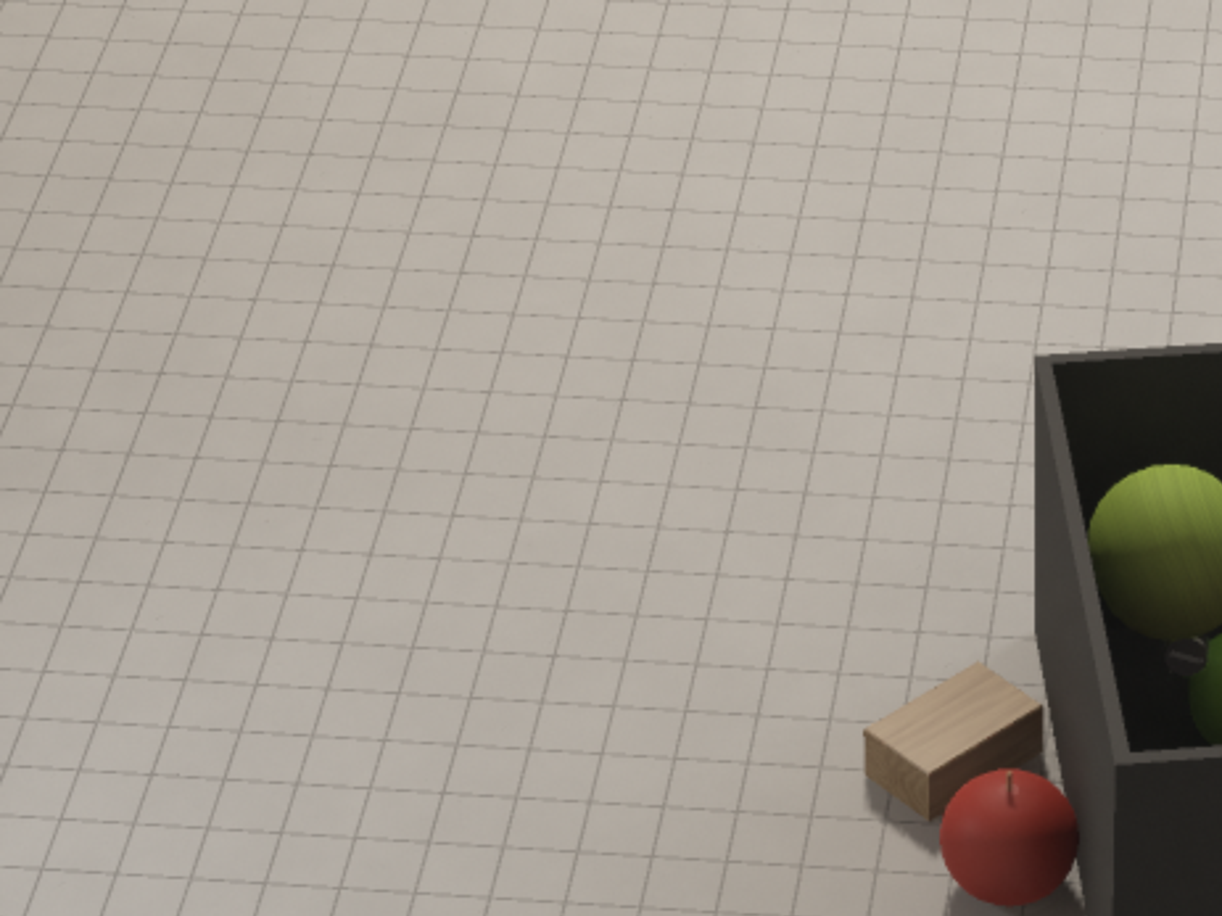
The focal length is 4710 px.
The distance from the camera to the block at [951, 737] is 7.4 feet.
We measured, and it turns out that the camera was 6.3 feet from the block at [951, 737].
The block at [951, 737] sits 6.3 feet from the camera.
